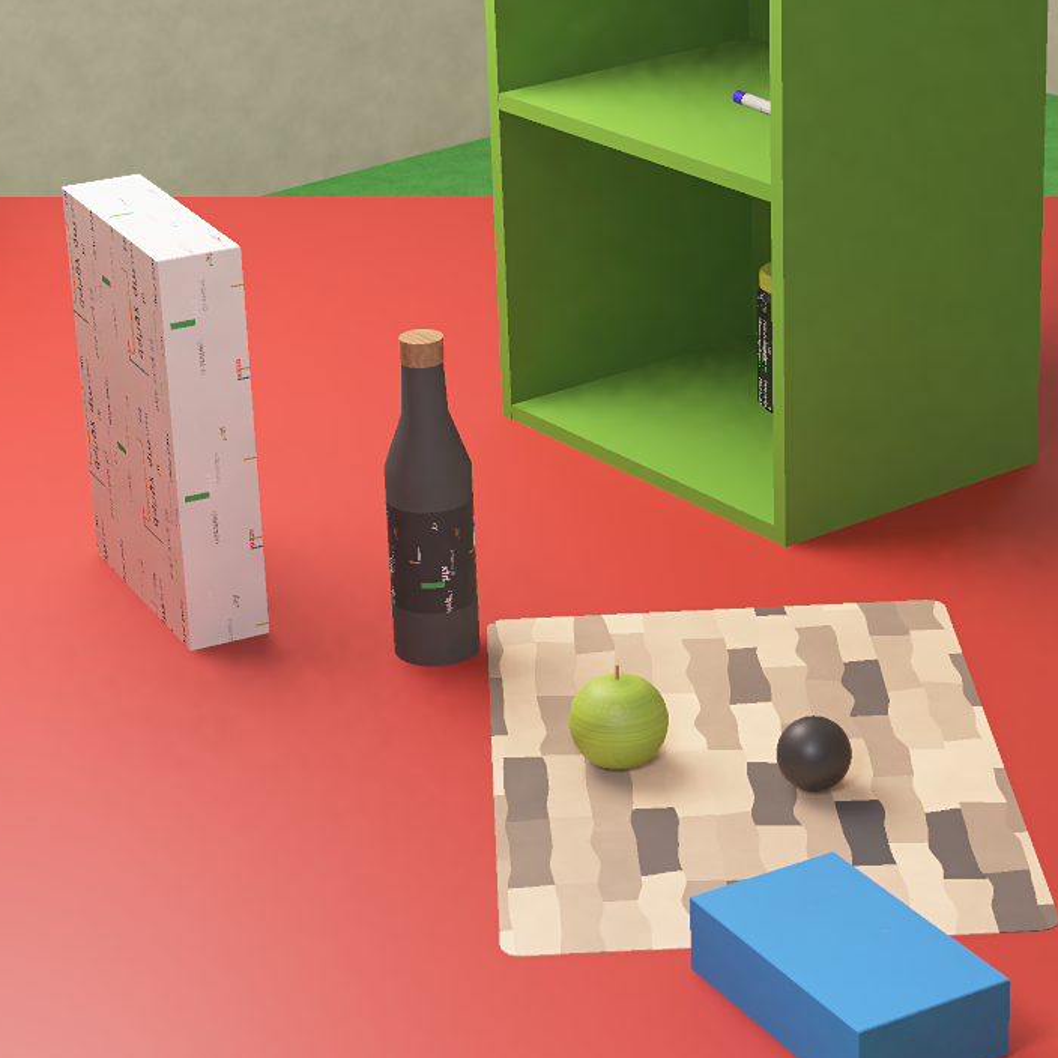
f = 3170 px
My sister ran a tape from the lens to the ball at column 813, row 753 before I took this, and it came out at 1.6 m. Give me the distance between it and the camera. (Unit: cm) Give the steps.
Depth ≈ 160.0 cm, as given
Answer: 160.0 cm
